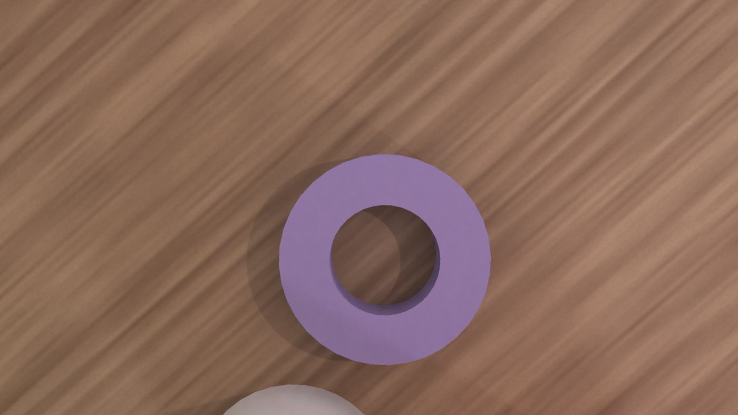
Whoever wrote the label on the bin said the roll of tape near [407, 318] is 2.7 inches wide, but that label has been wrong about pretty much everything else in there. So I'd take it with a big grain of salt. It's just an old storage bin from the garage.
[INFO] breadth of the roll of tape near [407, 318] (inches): 2.4
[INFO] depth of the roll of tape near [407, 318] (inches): 12.2
